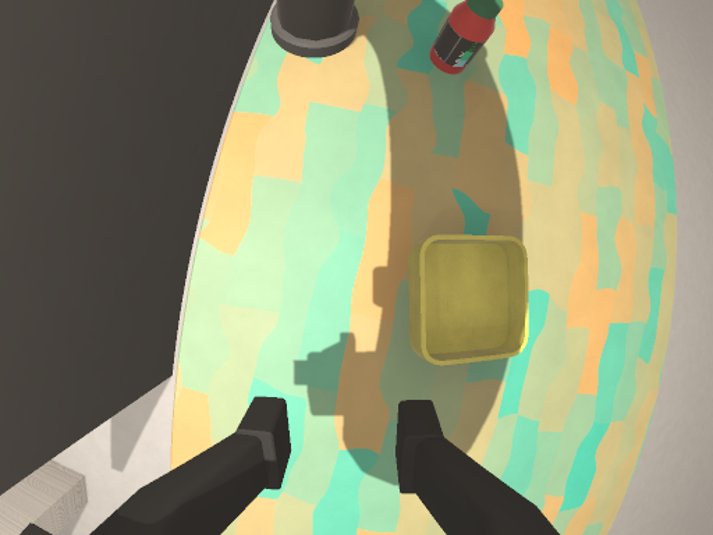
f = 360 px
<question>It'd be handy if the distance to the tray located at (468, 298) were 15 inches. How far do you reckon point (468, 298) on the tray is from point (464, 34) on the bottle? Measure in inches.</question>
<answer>about 9.6 inches</answer>
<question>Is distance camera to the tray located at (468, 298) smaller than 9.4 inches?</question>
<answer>no</answer>
